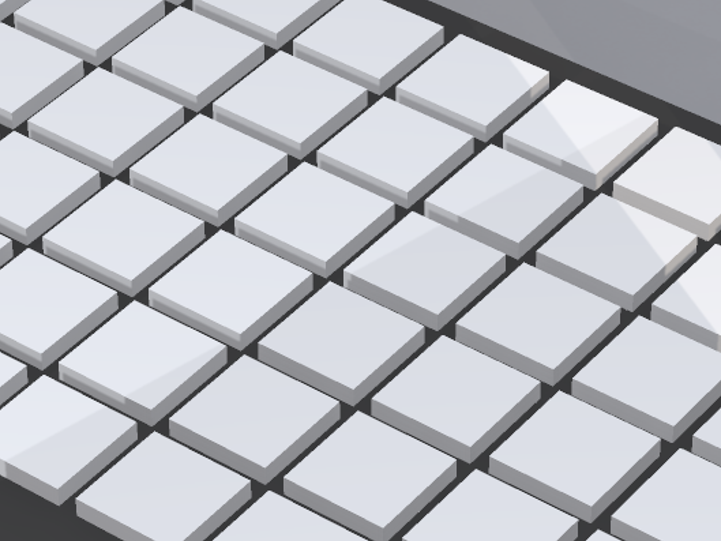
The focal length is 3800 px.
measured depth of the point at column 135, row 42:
56.2cm
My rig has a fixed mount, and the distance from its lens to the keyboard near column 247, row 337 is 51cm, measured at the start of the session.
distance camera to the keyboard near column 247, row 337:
51cm
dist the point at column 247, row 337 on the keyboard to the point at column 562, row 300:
4.3cm
